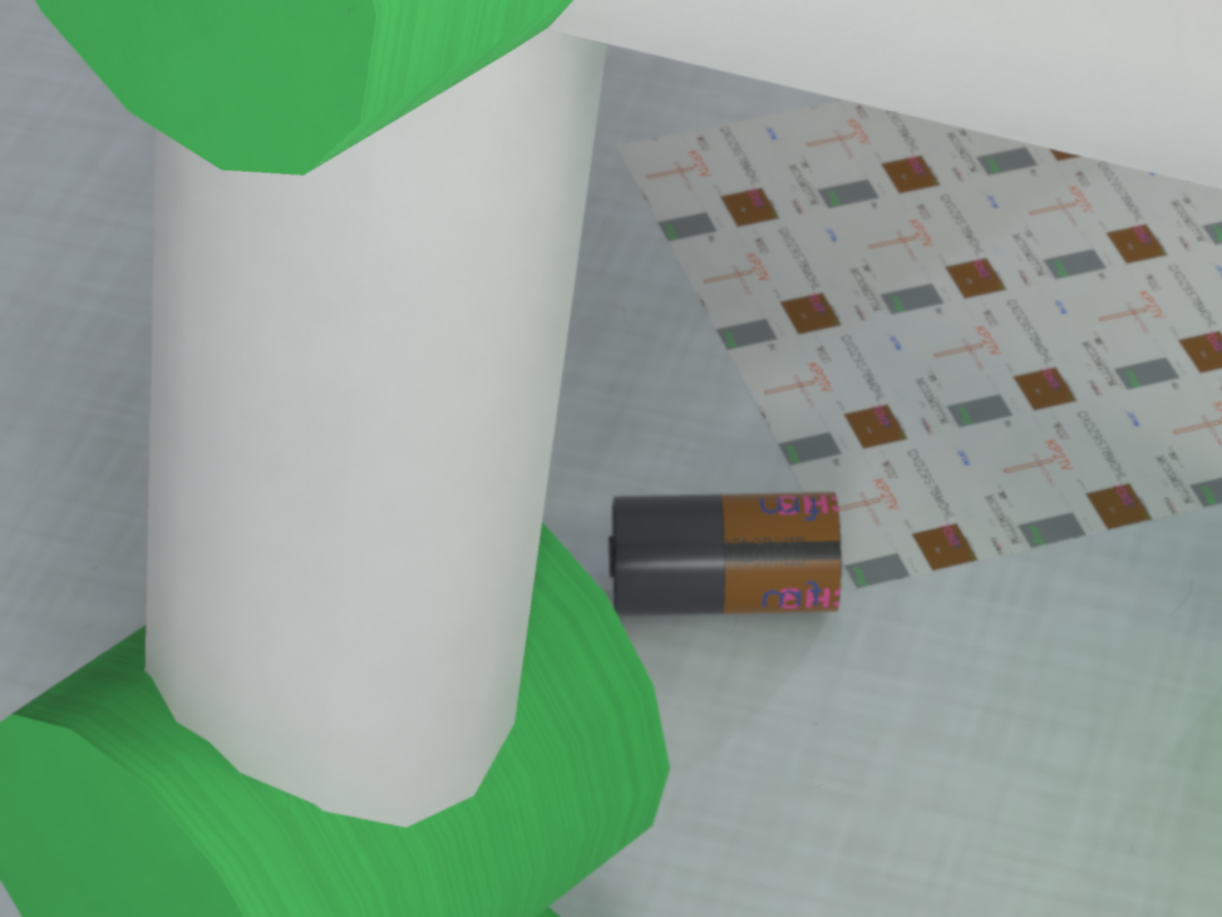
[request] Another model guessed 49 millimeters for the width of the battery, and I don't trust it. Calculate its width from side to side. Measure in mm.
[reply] Approximately 32 millimeters.
